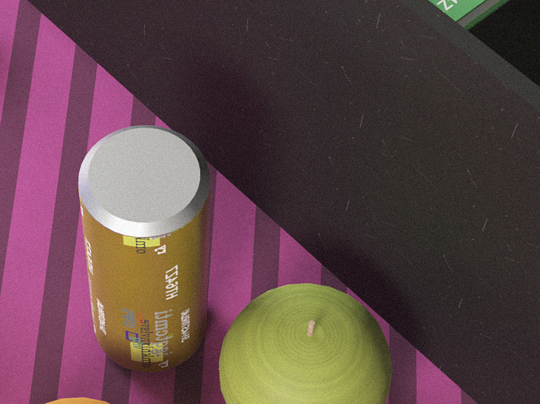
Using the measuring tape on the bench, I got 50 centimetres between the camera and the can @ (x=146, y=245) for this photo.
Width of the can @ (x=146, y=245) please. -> roughly 4 centimetres
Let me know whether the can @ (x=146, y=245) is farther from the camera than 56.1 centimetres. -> no
